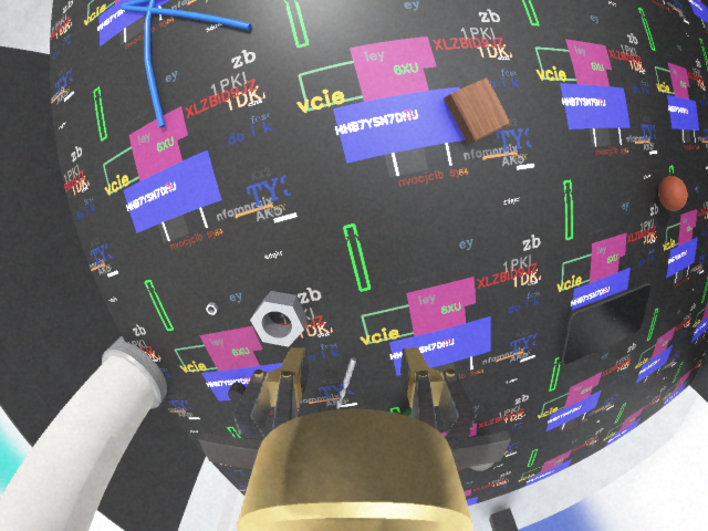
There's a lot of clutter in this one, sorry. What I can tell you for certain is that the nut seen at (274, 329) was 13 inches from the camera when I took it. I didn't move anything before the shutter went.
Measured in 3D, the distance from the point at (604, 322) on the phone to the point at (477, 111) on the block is 15 inches.
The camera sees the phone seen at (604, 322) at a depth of 14 inches.
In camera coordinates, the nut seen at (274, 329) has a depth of 13 inches.
